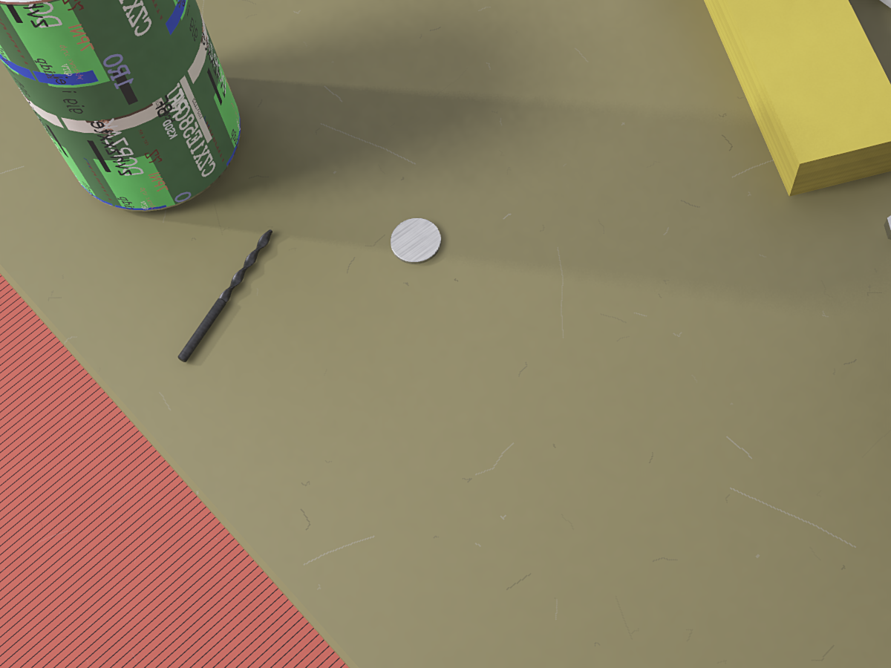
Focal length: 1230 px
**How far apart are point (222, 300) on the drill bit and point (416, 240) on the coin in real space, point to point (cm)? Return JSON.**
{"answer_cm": 7.2}

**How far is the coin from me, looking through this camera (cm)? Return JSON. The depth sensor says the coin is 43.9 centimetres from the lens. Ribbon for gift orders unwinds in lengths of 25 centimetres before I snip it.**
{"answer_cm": 43.9}

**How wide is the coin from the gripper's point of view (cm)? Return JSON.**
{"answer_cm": 1.8}

